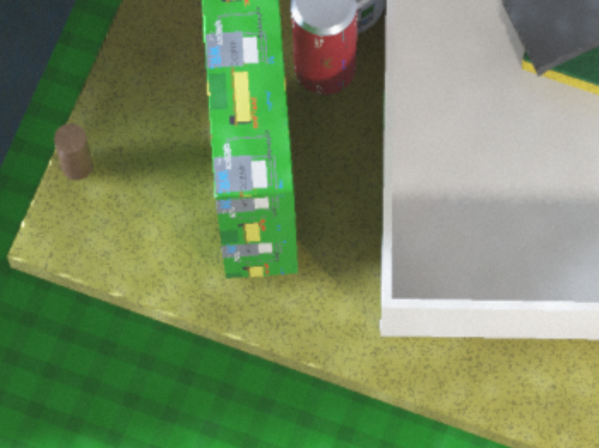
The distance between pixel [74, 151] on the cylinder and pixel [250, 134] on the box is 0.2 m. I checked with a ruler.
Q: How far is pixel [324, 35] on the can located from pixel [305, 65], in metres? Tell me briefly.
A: 0.08 m
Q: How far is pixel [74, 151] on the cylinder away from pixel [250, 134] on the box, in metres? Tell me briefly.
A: Using the given value, 0.2 m.
